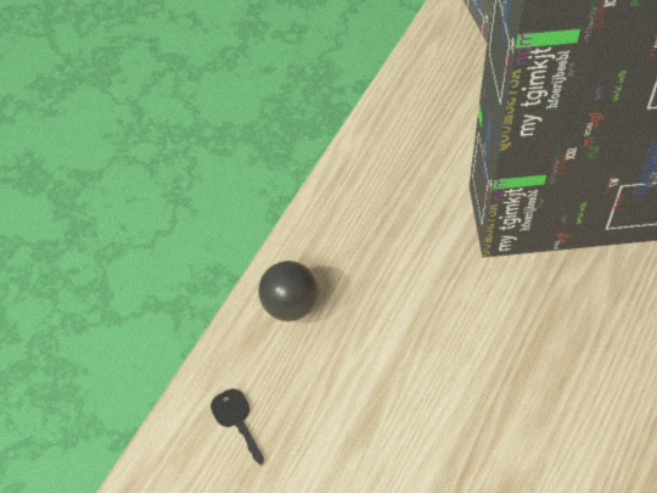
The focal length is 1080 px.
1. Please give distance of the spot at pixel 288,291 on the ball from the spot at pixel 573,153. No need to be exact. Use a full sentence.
The Euclidean distance from the spot at pixel 288,291 on the ball to the spot at pixel 573,153 measures 20 centimeters.
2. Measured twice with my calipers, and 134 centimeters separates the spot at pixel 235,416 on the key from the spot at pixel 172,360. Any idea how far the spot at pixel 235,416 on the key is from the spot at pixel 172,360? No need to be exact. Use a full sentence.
From the spot at pixel 235,416 on the key to the spot at pixel 172,360 it is 134 centimeters.
